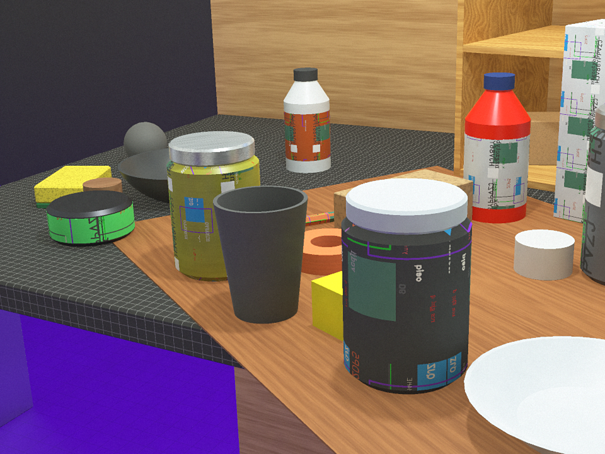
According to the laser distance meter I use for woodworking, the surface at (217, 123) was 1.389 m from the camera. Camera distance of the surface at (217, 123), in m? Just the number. 1.389
